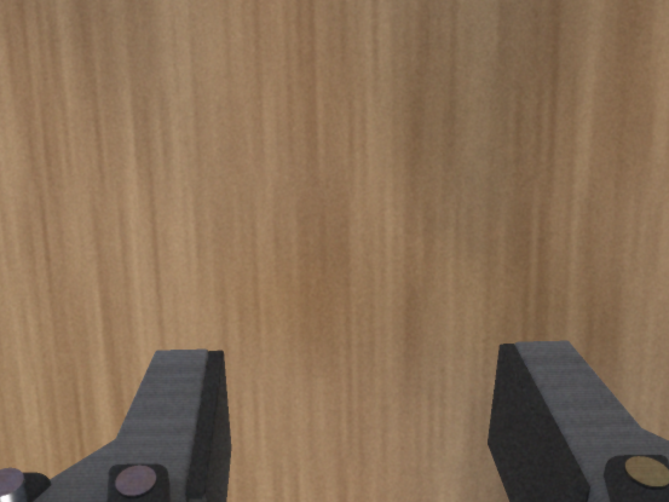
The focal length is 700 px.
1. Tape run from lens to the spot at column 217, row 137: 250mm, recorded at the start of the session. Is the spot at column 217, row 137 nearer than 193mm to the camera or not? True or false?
false
